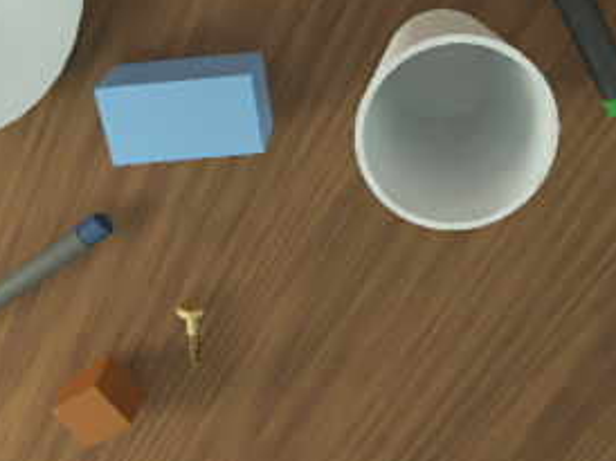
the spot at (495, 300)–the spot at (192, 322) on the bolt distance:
17 centimeters
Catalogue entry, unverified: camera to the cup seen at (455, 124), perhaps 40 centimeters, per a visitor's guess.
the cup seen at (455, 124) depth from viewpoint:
43 centimeters
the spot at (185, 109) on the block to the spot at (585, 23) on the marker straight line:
19 centimeters
